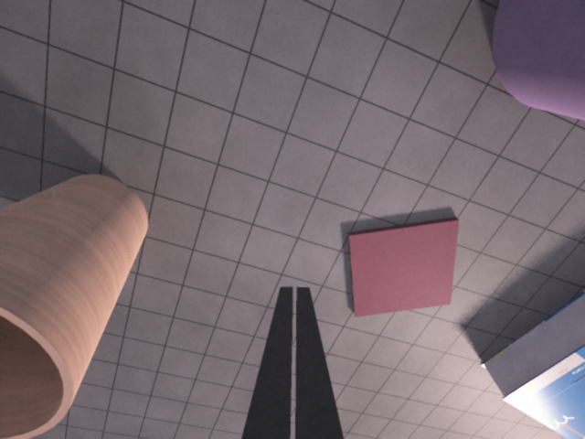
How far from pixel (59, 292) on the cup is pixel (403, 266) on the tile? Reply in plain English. Taking depth into account, pixel (403, 266) on the tile and pixel (59, 292) on the cup are 7.6 inches apart.
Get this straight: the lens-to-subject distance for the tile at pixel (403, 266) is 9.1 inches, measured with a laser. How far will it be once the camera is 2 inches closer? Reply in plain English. Going by the figure you gave, it's 7.1 inches.
